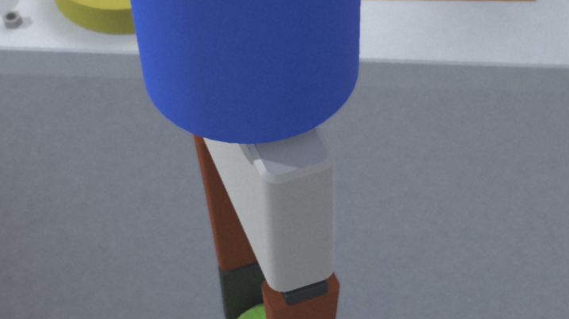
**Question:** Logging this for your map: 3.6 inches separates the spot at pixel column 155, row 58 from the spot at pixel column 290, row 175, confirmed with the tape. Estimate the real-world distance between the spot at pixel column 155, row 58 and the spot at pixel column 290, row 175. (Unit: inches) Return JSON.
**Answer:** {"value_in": 3.6}

